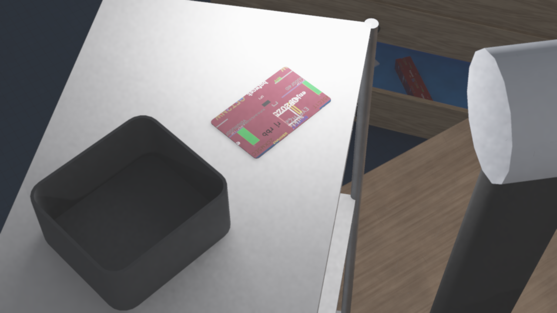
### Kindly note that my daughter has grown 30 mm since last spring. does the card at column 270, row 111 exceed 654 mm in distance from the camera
yes

